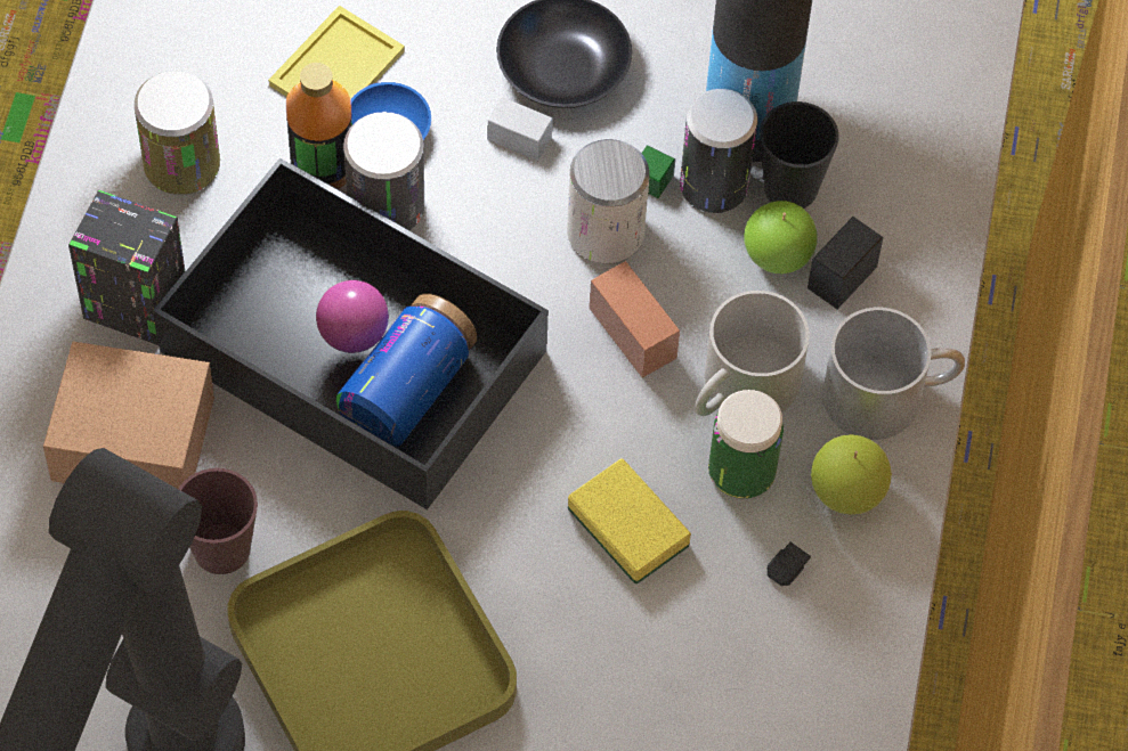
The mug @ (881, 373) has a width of 0.12 m.
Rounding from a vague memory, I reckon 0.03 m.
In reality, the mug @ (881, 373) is 0.12 m wide.
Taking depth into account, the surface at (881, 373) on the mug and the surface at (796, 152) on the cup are 0.24 m apart.
